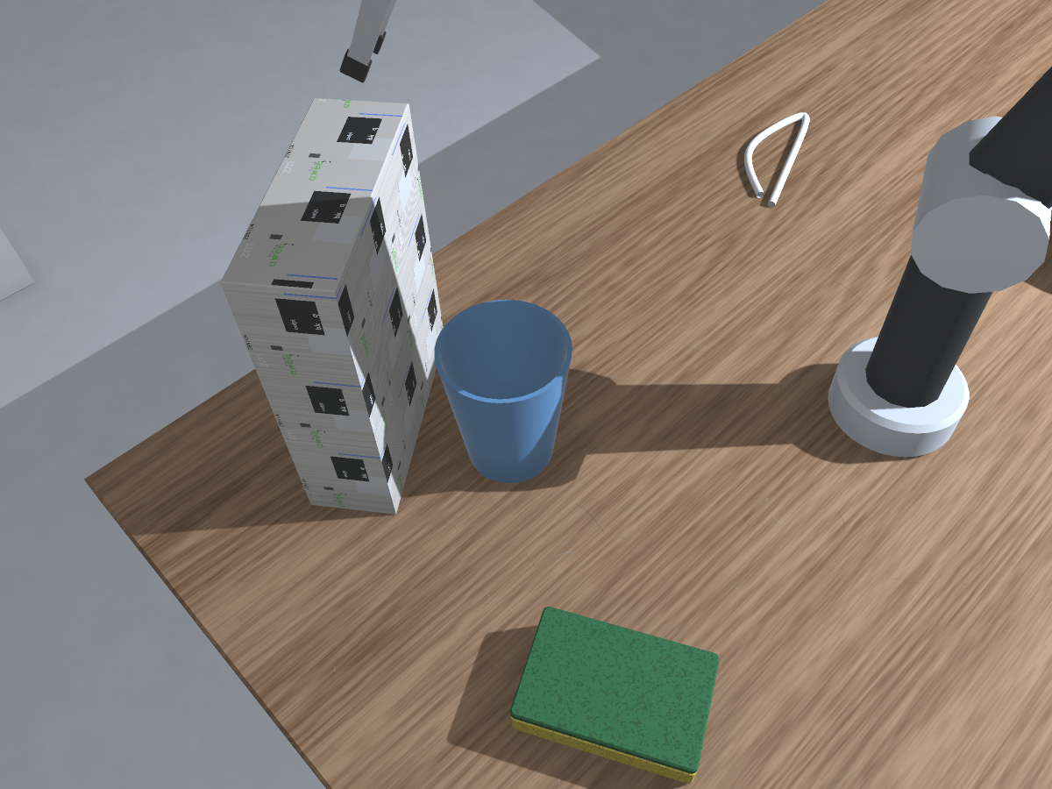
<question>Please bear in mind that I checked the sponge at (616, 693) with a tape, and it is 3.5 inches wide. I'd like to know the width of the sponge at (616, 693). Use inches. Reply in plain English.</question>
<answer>3.5 inches wide.</answer>
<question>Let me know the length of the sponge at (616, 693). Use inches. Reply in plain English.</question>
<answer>5.1 inches end to end.</answer>
